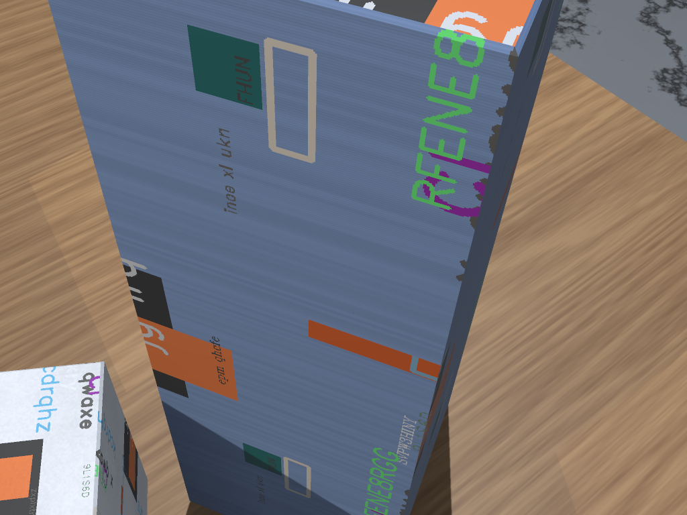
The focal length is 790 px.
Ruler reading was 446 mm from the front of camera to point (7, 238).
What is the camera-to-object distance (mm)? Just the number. 446
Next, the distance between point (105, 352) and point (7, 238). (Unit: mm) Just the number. 101
